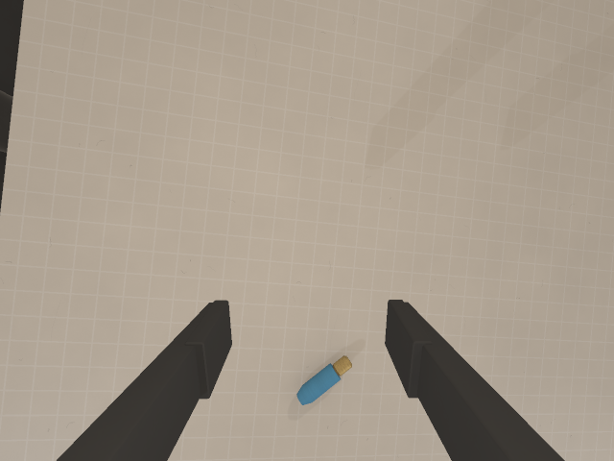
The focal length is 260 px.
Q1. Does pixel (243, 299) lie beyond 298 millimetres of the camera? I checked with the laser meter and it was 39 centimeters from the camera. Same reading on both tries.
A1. yep

